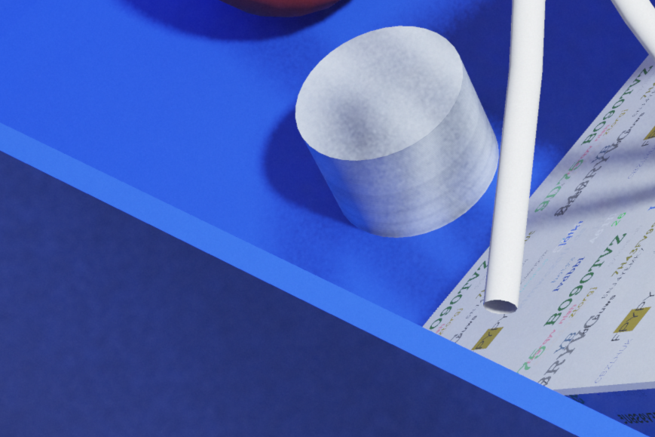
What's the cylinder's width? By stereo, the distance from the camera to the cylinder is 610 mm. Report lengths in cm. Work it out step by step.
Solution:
Depth = 61.0 cm (from the question)
Endpoints: (320, 171), (476, 93)
Apparent span = √((476 − 320)² + (171 − 93)²) = 174 px
Focal length ≈ 2600 px
Real span = depth × apparent span / focal length = 61.0 × 174 / 2600 = 4.1 cm
